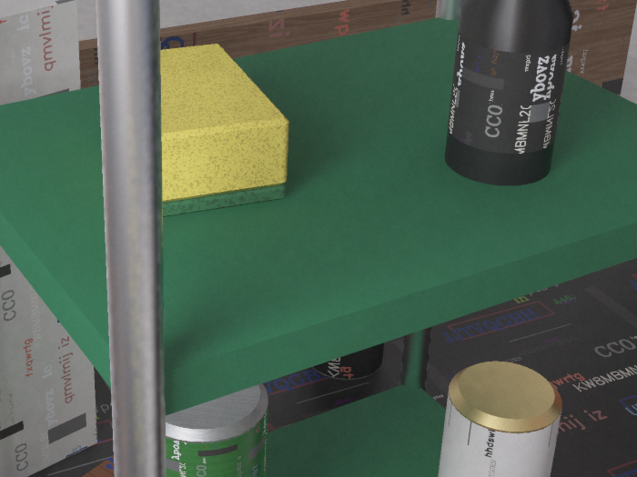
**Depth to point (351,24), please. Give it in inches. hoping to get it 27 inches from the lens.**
I'd estimate 43.5 inches.

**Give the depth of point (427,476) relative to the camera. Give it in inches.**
Close to 29.1 inches.

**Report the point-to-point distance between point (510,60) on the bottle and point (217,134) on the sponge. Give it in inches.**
~4.7 inches

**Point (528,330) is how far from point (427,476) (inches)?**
I get 8.2 inches.

